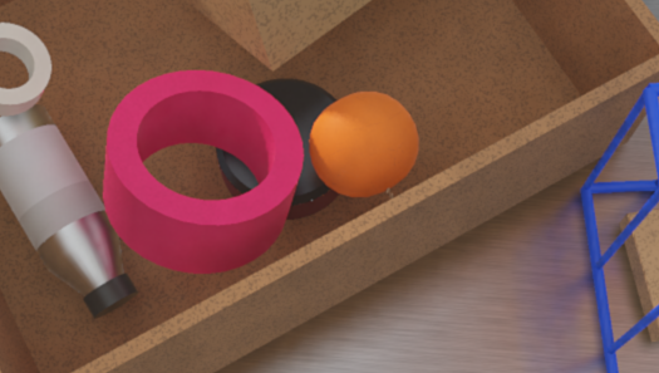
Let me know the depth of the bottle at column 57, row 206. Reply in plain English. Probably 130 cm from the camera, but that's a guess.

Along the camera's viewing axis, the bottle at column 57, row 206 is 61.9 cm out.

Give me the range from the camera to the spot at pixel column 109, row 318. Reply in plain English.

The distance between the lens and the spot at pixel column 109, row 318 is 64.8 cm.

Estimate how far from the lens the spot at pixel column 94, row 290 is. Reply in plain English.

Relative to the camera, the spot at pixel column 94, row 290 sits at a depth of 62.2 cm.

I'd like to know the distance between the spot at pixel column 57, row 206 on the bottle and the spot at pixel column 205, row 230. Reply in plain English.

Between the spot at pixel column 57, row 206 on the bottle and the spot at pixel column 205, row 230, the distance is 11.4 cm.

